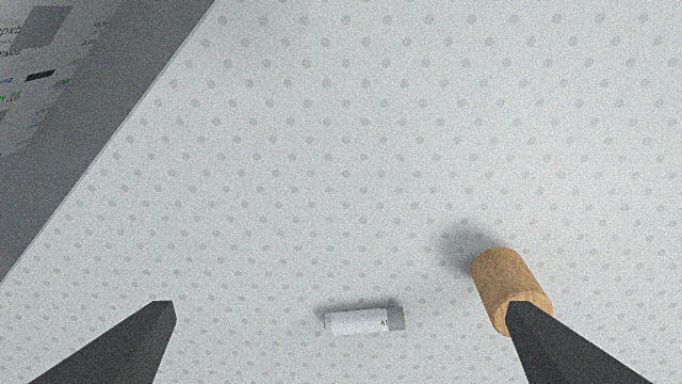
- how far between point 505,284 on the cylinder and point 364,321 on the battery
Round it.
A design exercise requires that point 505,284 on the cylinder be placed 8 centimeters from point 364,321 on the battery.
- 9 centimeters.
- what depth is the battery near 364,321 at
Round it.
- 25 centimeters.
